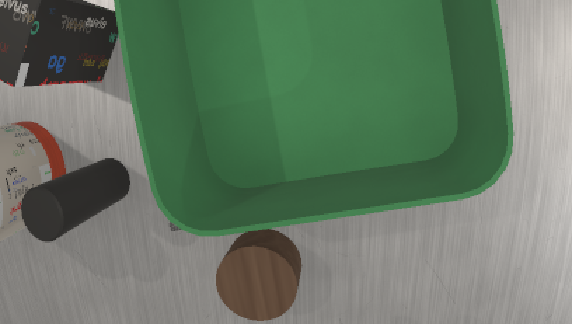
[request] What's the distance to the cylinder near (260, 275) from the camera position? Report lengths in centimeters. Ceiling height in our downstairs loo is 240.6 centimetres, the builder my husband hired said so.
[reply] around 21 centimeters
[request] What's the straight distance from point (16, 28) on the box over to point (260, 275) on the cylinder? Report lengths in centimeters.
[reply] around 16.4 centimeters
